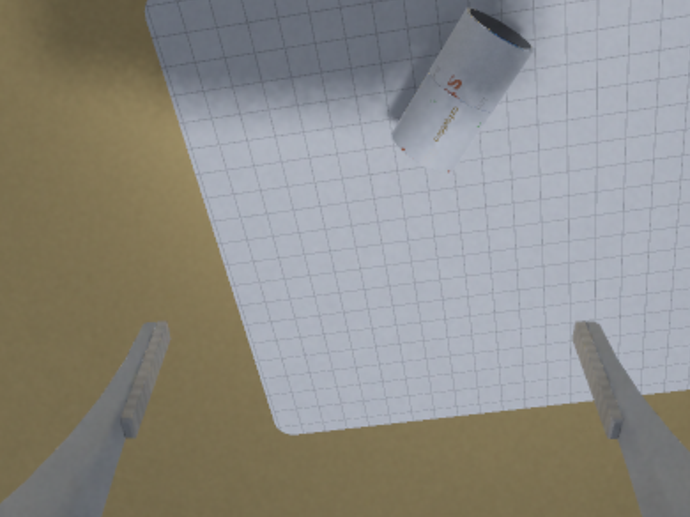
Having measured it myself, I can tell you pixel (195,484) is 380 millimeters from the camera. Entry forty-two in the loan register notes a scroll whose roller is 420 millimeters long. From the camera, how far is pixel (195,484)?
380 millimeters.

